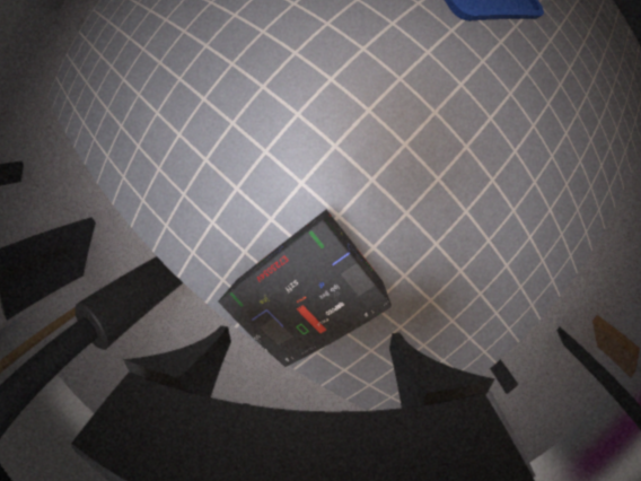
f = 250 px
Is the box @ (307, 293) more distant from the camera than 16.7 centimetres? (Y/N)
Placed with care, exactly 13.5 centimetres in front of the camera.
N.
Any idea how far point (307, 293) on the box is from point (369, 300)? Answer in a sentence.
It comes to 3.4 centimetres.
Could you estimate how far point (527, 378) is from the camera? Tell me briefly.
77.4 centimetres.
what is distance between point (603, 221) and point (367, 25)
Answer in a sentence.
It comes to 28.7 centimetres.
